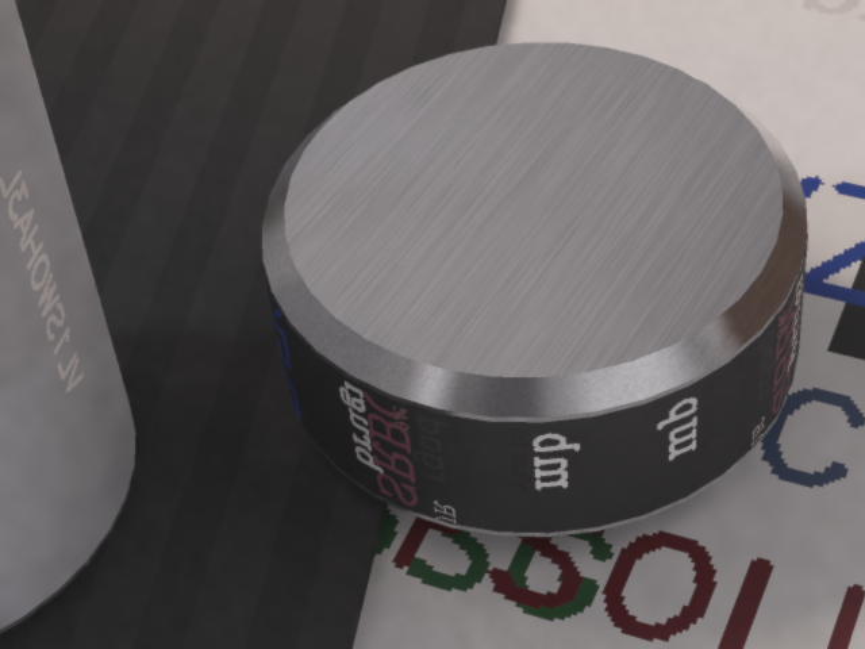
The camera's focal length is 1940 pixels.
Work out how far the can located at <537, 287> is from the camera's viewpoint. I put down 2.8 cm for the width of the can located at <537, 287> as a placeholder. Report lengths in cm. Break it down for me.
Real span ~ 8.1 cm
Endpoints: (268, 289), (803, 289)
Span in pixels = 803 - 268 = 535 px
Distance = focal length * real span / span in pixels = 1940 * 8.1 / 535 = 29.4 cm
